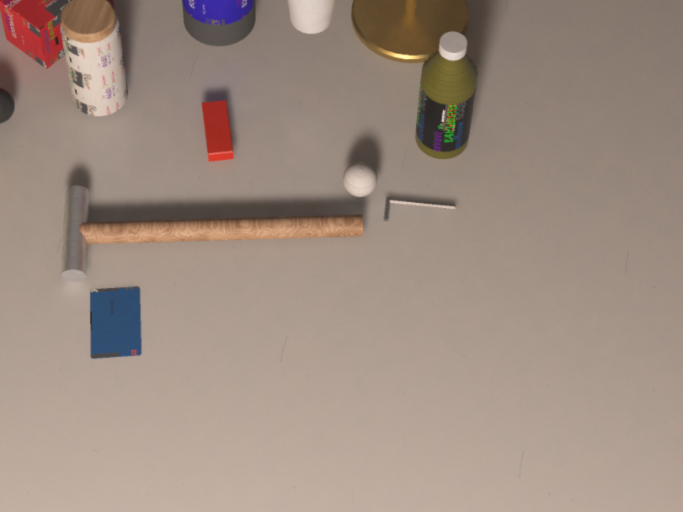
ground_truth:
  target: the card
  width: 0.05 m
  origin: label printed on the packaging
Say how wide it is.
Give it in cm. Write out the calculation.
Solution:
Physical span ≈ 5.0 cm (your figure)
So the width is 5.0 cm.
